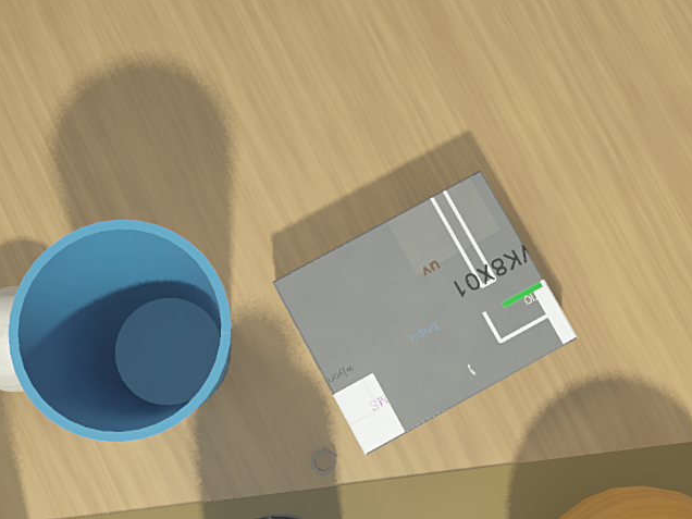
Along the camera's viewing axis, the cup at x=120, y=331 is 430 millimeters out.
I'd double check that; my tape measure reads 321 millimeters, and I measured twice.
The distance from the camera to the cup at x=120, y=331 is 321 millimeters.
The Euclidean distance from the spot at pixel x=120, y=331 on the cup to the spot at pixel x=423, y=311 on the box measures 90 millimeters.
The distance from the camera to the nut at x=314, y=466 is 314 millimeters.
